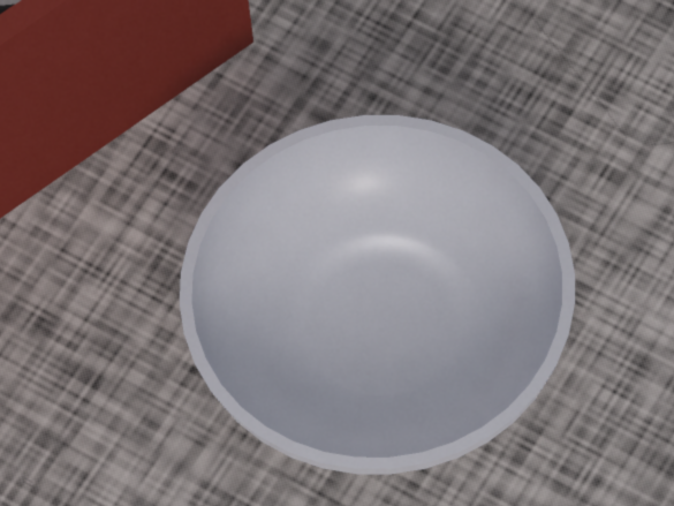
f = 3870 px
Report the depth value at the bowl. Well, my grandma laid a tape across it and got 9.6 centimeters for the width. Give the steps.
Actual size = 9.6 cm (as stated)
Edges: (180, 294), (574, 294)
Size in pixels = 574 - 180 = 394 px
Distance from the camera = focal length × actual size / size in pixels = 3870 × 9.6 / 394 = 94.3 cm
